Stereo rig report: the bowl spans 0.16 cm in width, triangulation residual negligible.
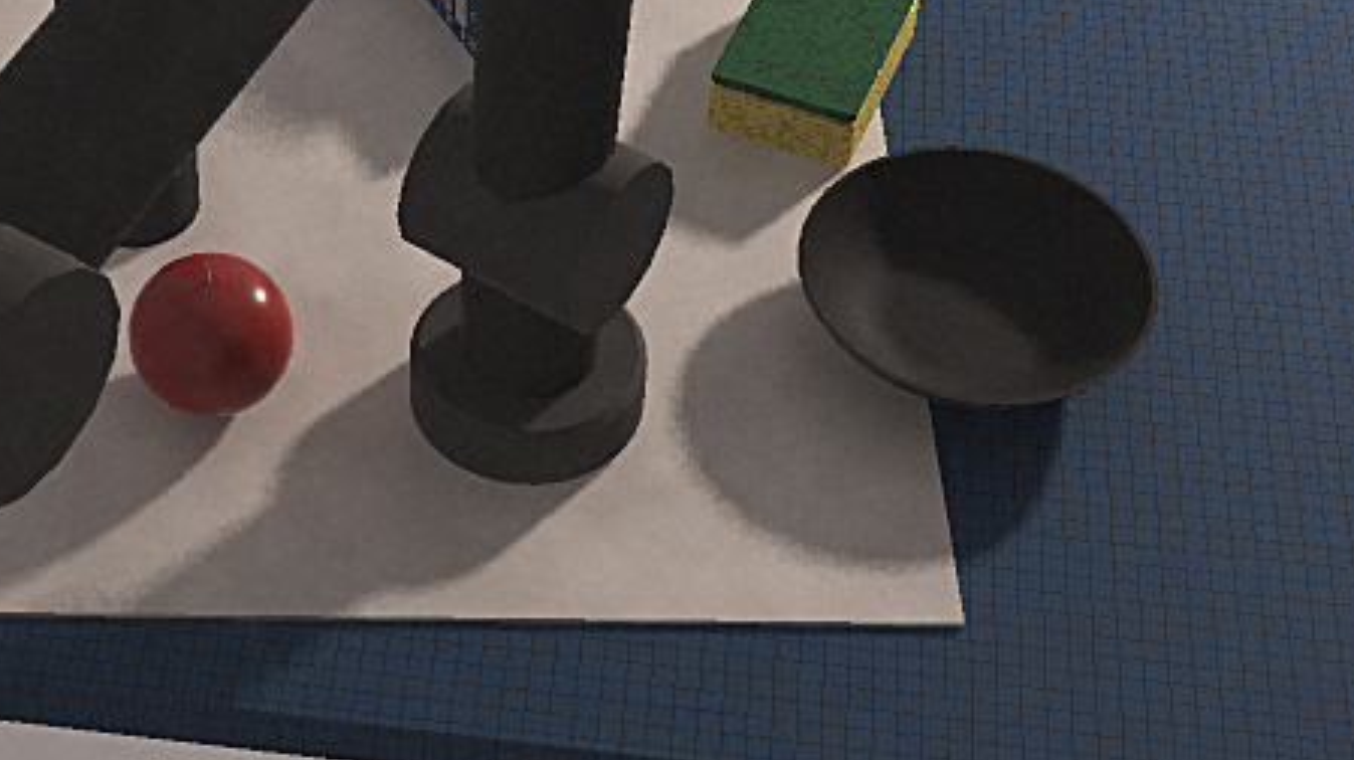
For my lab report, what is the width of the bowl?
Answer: Roughly 0.16 m. The 0.16 cm figure must have the wrong number or unit.
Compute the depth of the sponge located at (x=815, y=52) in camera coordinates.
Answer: 1.47 m
